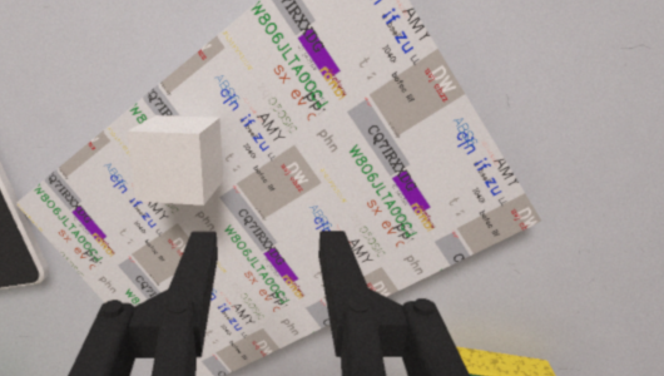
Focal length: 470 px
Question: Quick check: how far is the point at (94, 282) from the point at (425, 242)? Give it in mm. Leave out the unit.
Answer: 185

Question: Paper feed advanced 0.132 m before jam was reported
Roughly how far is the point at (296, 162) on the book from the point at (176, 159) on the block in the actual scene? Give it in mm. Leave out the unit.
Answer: 58

